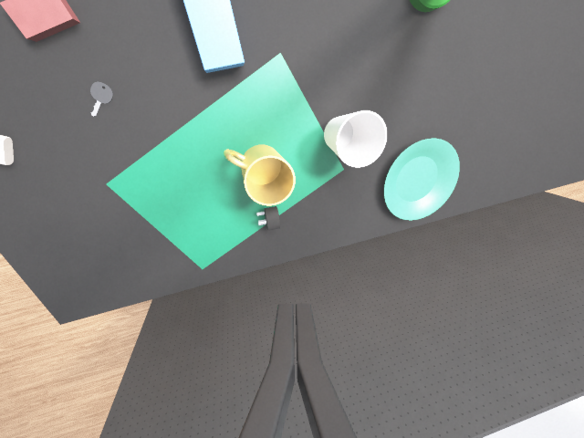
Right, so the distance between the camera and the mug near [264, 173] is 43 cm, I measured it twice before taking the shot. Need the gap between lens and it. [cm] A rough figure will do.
43 cm

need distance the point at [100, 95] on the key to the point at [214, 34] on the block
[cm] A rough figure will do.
18 cm

